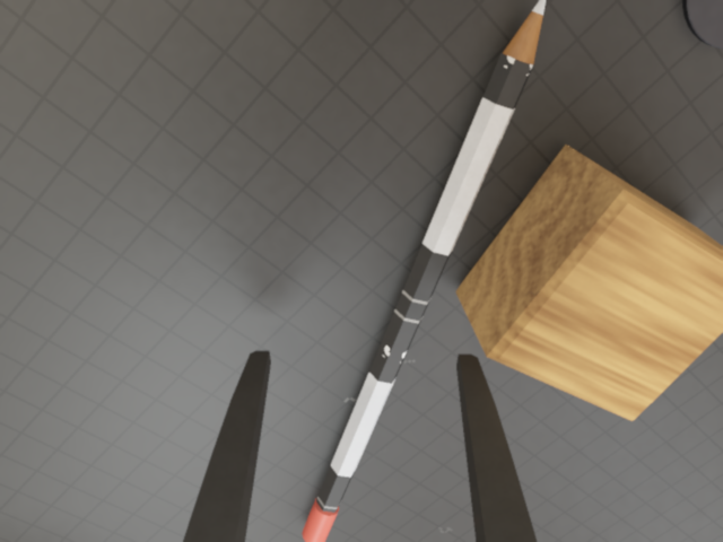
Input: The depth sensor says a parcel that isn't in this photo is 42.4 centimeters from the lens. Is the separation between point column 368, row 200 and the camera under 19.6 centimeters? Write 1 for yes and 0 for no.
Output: 1
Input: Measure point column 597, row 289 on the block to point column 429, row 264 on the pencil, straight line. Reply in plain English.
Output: Close to 3.4 centimeters.
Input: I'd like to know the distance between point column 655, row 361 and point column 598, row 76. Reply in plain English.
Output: Approximately 5.9 centimeters.
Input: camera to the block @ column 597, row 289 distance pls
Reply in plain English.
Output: Looks like 11.2 centimeters.
